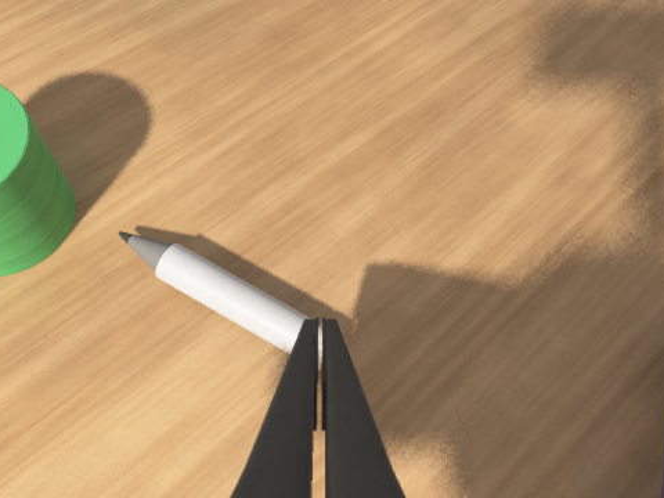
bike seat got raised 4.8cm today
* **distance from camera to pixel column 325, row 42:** 26.3cm.
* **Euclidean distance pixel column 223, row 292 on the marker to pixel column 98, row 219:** 6.2cm.
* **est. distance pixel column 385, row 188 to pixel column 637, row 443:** 12.9cm.
